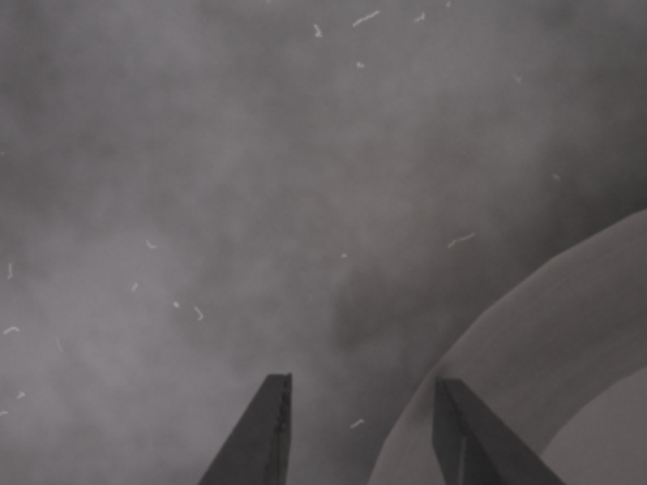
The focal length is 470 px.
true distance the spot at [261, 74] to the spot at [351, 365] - 9 cm.
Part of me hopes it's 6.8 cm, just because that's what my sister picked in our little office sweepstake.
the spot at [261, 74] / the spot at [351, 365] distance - 9 cm.
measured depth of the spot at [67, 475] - 15.5 cm.
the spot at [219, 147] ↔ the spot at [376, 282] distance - 6 cm.
